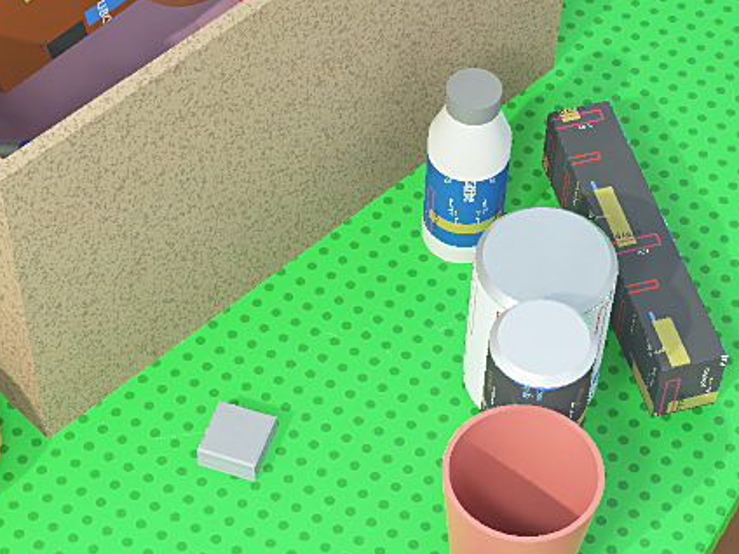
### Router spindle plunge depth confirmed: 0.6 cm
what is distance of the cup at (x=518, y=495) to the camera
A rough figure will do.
Approximately 110 cm.

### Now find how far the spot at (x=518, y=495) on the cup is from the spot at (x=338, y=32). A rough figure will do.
Approximately 26 cm.

